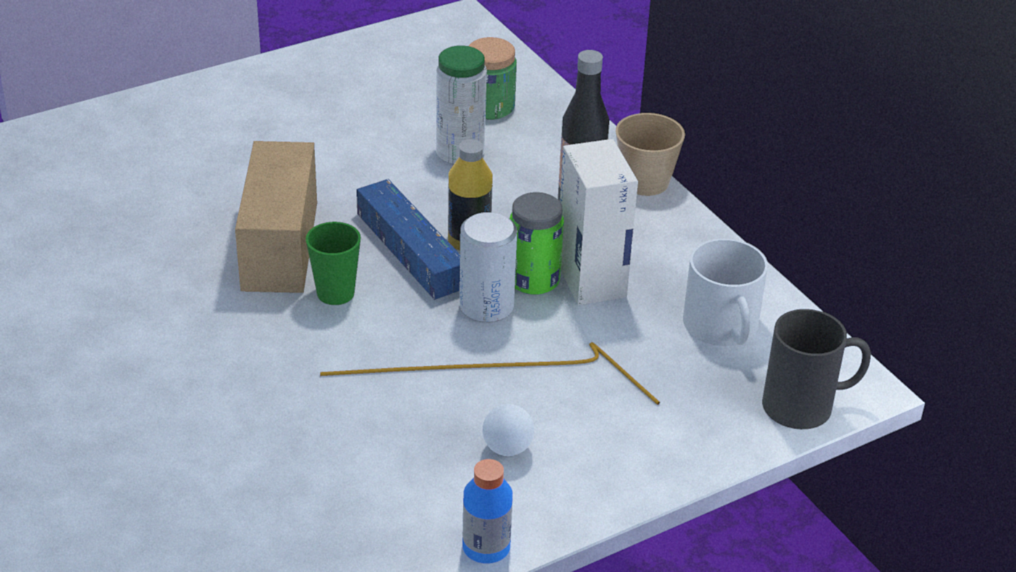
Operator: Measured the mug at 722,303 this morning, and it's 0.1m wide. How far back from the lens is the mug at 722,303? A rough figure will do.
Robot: 2.2m
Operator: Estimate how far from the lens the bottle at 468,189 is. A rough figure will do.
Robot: 2.4m
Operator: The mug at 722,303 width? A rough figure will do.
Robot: 0.1m
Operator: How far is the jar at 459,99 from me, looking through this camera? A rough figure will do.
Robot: 2.5m
